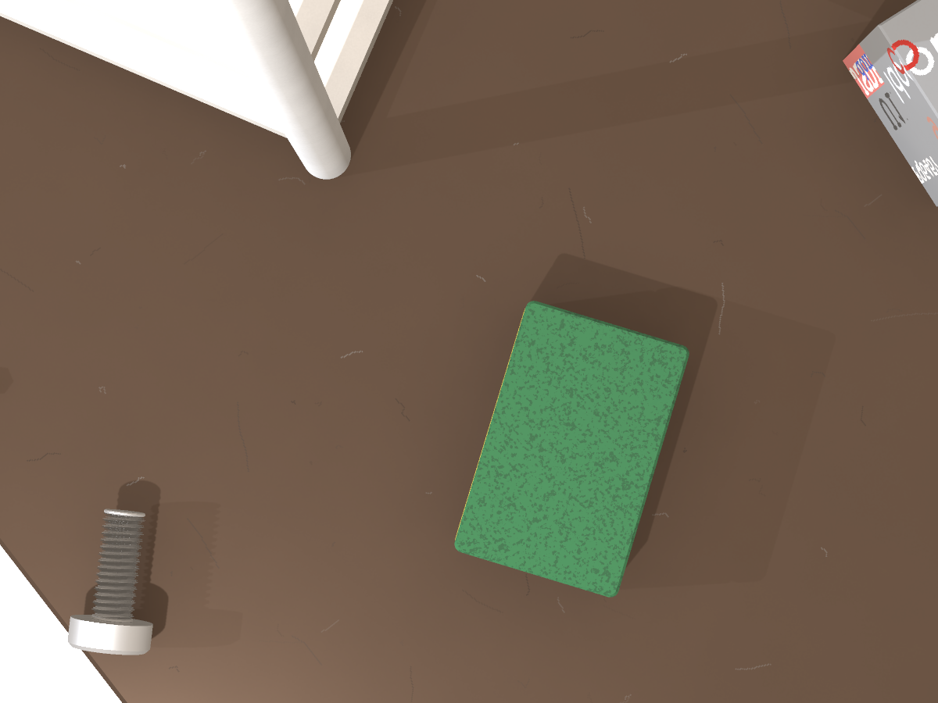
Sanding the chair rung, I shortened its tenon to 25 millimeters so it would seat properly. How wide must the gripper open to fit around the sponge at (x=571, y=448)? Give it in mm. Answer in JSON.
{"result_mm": 62}
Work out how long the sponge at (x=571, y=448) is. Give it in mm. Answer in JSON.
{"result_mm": 95}
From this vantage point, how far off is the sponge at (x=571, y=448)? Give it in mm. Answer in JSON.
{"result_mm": 782}
